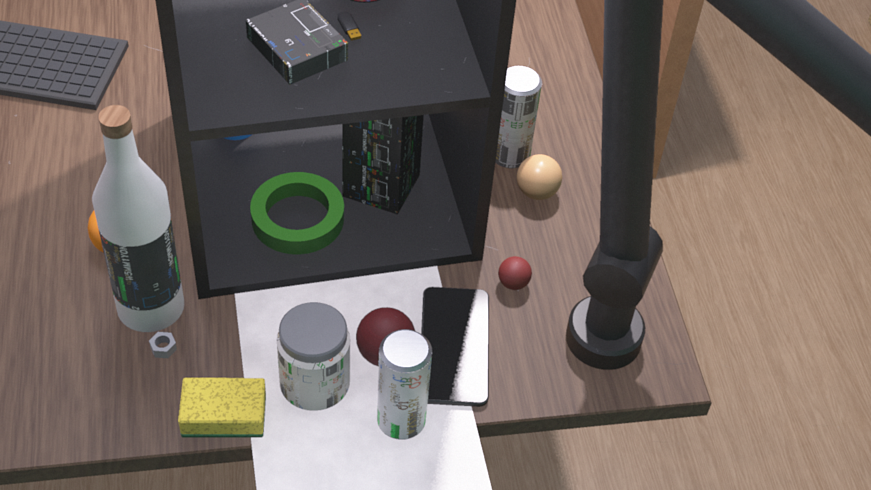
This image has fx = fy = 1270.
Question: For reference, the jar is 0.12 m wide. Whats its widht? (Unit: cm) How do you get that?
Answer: Real span = 12.0 cm (your figure)
No estimate is needed, so the answer is 12.0 cm.
